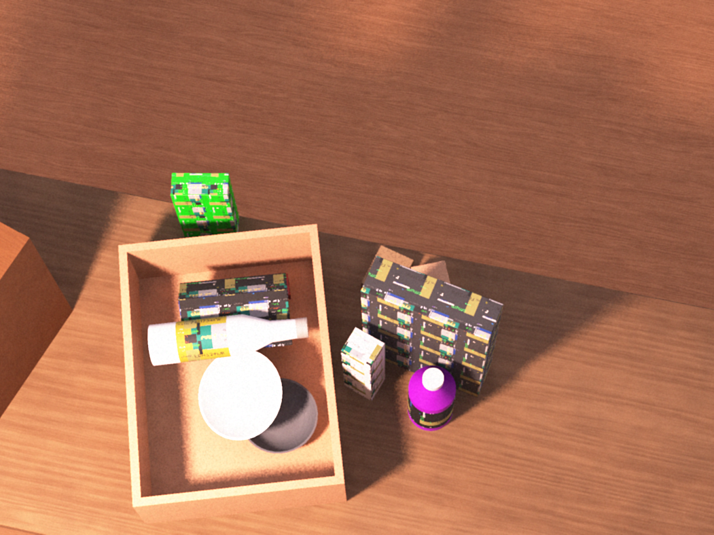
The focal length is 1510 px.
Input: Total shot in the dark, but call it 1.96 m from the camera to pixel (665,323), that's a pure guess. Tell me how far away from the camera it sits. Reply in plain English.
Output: The z-distance from the camera to pixel (665,323) is 2.34 m.
